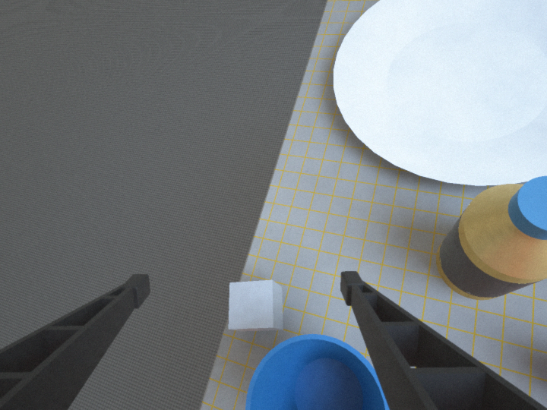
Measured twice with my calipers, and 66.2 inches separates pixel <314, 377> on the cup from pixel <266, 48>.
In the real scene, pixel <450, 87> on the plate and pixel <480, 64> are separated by 1.6 inches, point to point.
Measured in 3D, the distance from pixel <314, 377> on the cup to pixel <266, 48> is 66.2 inches.
